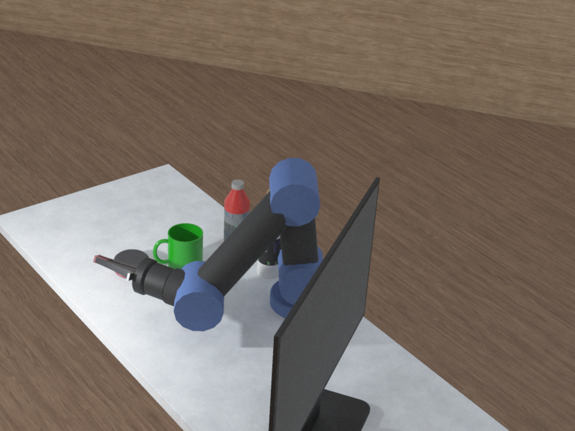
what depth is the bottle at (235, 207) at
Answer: 2.57 m
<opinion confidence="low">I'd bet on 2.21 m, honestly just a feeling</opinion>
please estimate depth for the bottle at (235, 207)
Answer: 2.57 m
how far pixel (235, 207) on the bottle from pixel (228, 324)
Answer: 0.33 m
